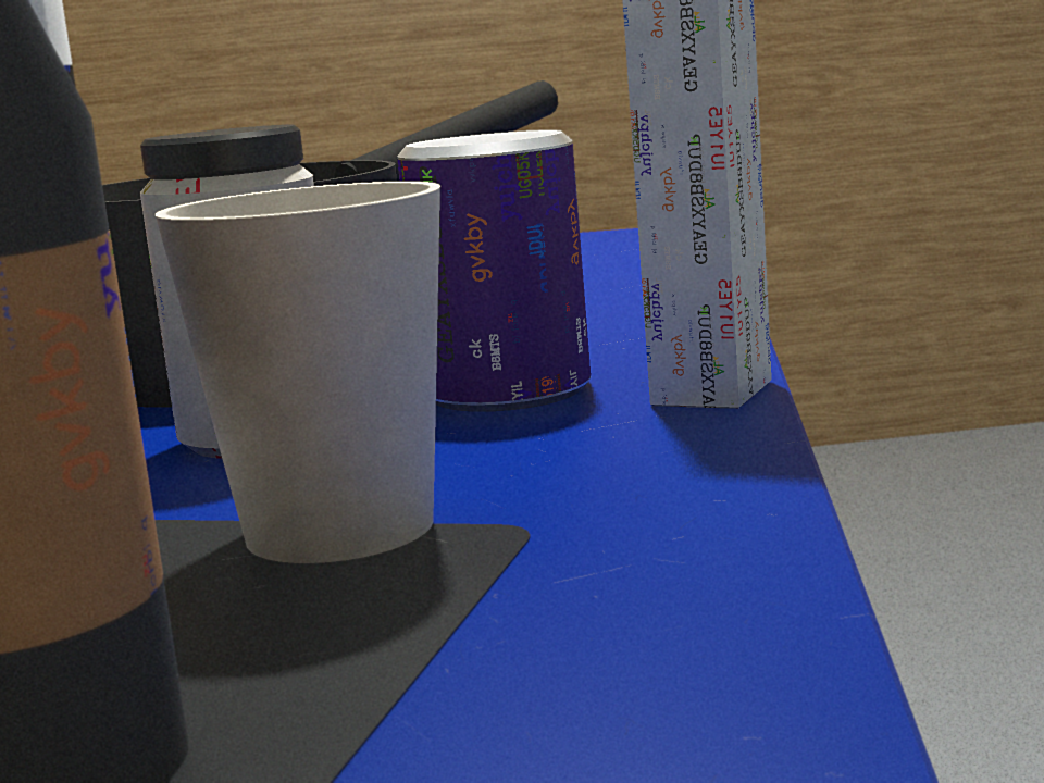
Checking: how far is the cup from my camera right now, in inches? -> 16 in.
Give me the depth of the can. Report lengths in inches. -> 23 in.
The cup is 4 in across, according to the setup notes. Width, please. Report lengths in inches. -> 4 in.
